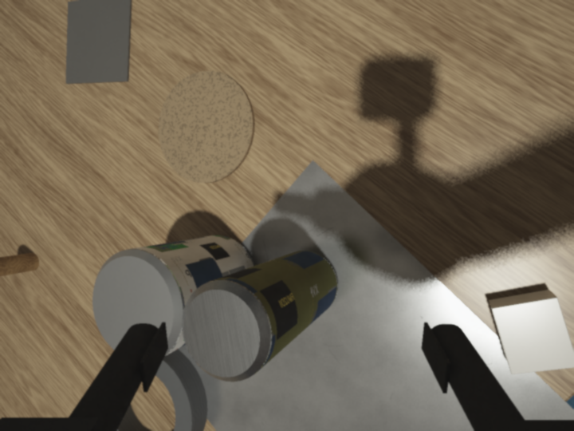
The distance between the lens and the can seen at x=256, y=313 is 201 mm.
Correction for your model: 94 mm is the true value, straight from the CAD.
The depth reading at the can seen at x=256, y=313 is 94 mm.
